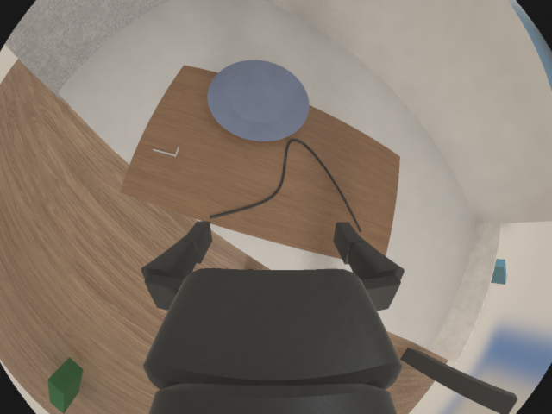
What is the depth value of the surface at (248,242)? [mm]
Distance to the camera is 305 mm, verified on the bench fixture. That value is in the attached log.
305 mm

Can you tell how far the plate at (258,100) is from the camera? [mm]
319 mm

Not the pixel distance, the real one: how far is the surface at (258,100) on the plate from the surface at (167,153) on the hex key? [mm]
183 mm

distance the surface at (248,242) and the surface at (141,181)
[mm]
202 mm

